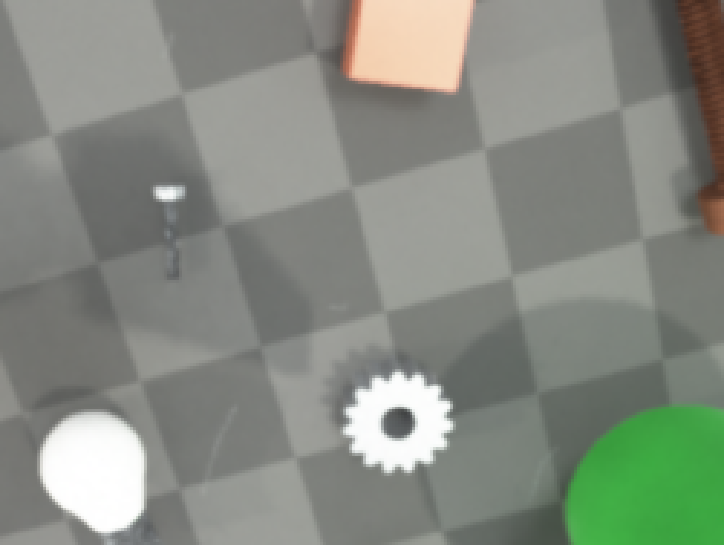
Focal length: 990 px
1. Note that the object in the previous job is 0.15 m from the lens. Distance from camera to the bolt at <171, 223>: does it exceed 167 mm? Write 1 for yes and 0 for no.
1
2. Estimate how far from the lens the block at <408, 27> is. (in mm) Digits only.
217
